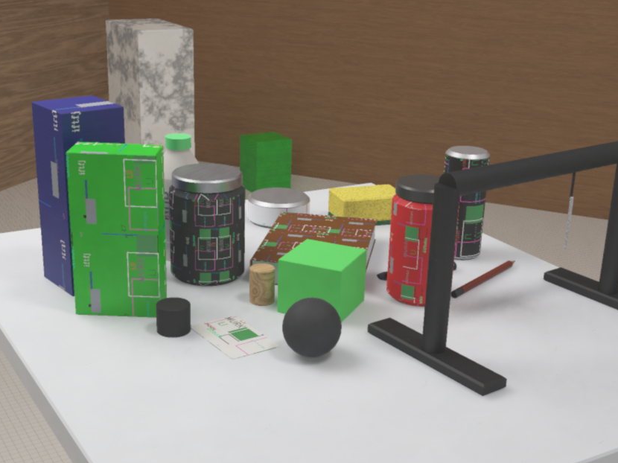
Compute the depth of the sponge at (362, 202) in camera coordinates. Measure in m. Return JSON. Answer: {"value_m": 1.266}
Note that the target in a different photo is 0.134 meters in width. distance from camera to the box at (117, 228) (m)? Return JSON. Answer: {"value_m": 0.946}
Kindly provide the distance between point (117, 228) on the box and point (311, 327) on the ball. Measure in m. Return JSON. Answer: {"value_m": 0.227}
